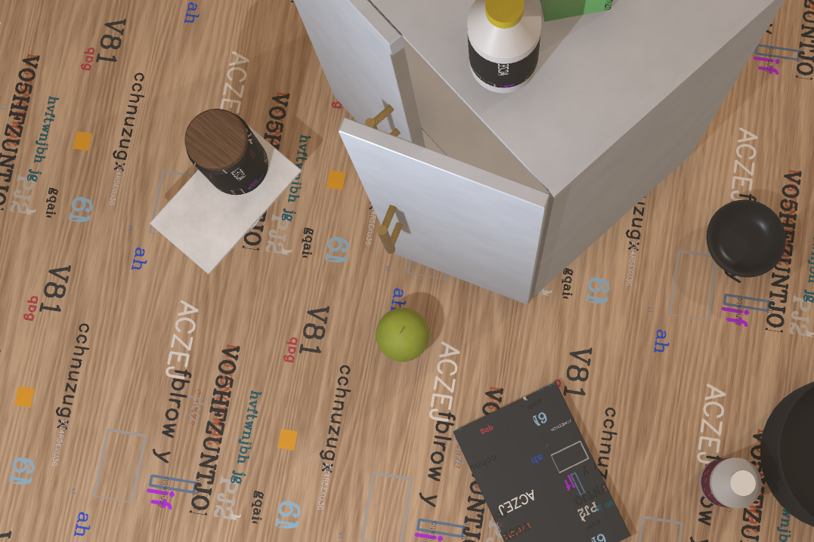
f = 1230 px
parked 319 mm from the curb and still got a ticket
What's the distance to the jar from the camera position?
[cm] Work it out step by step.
True size ≈ 7.9 cm
Opposite edges: (203, 174), (249, 128)
Apparent size = √((249 − 203)² + (174 − 128)²) = 65 px
Distance = focal length × true size / apparent size = 1230 × 7.9 / 65 = 149.5 cm
